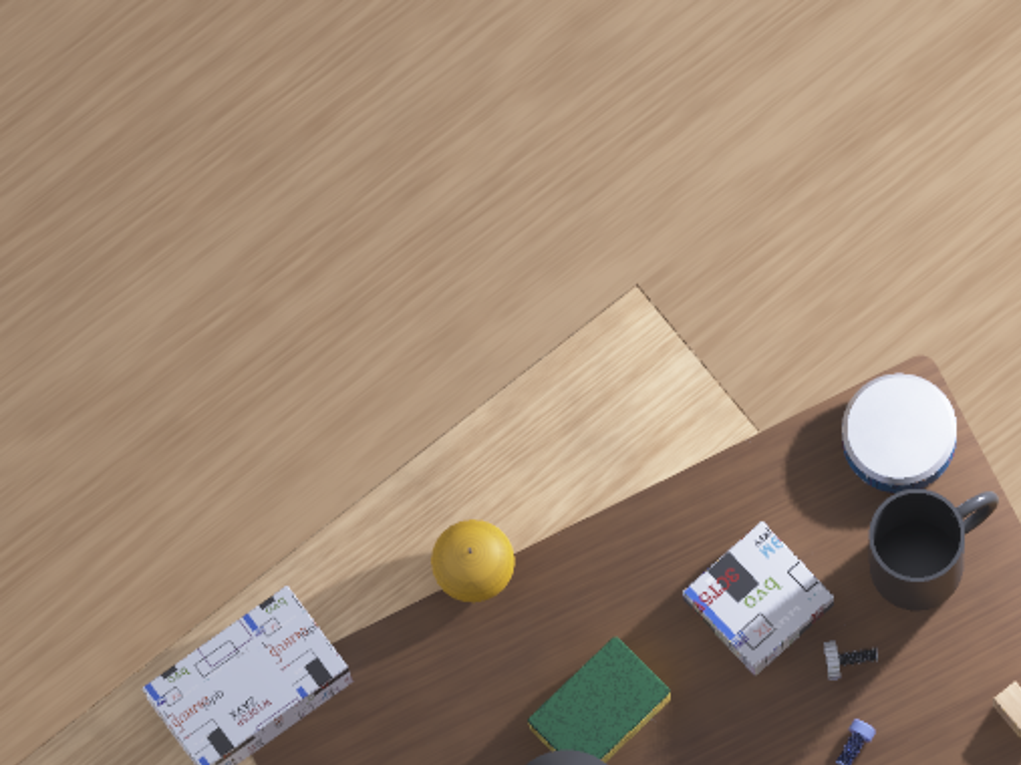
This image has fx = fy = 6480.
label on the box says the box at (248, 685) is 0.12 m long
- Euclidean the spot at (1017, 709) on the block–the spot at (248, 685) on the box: 0.52 m.
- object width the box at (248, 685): 0.08 m.
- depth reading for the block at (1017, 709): 4.38 m.
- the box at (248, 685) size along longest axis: 0.12 m.
